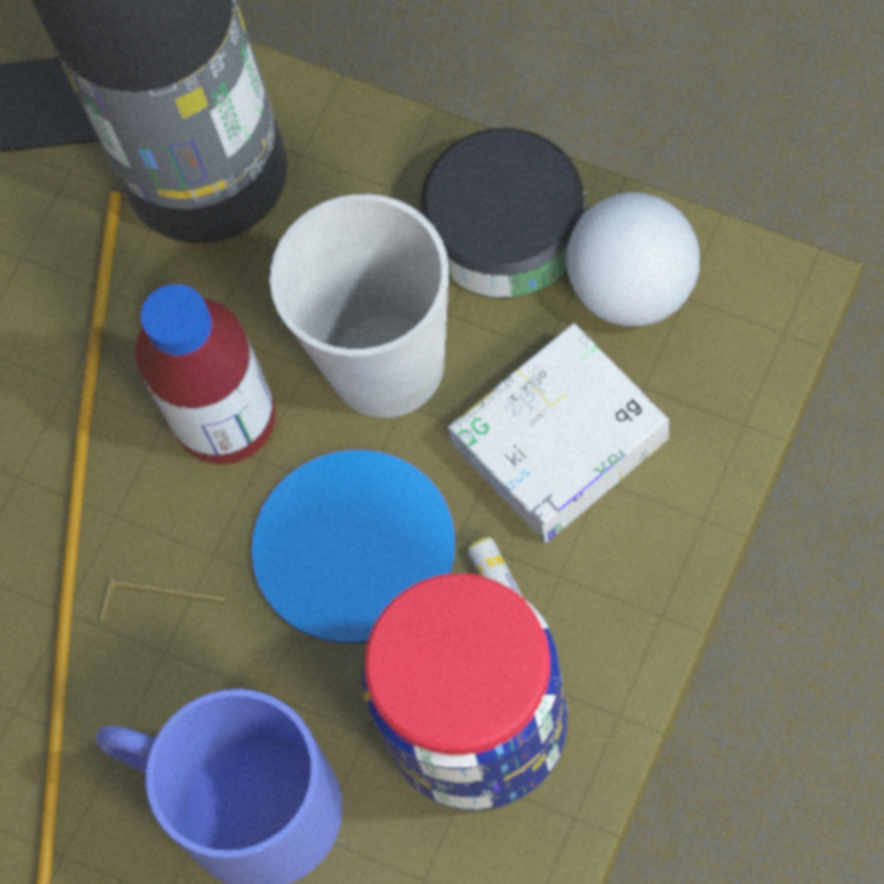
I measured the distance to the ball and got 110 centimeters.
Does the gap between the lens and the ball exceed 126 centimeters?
No
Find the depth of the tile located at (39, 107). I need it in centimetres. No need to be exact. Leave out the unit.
120
